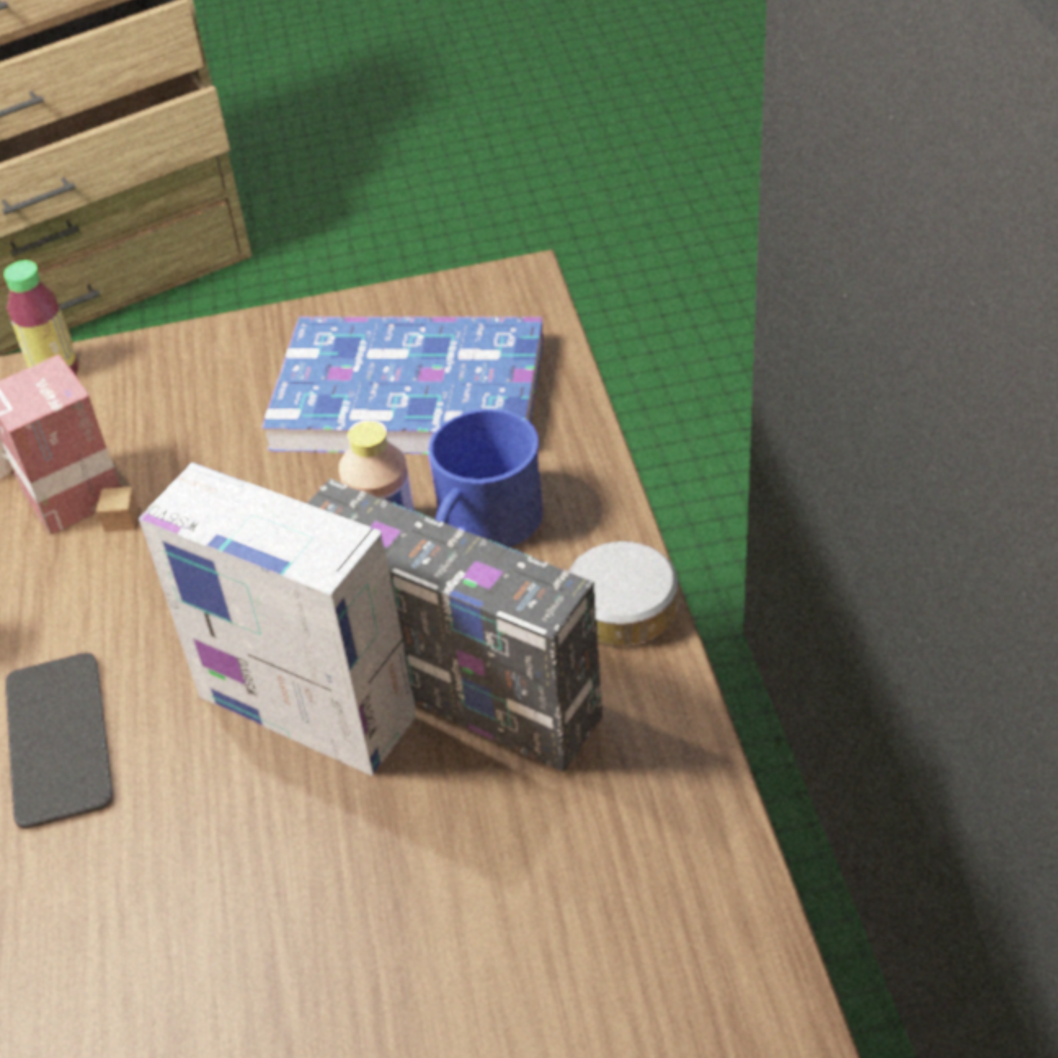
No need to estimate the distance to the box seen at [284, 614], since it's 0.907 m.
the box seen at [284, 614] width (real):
0.17 m.
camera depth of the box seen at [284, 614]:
0.907 m.
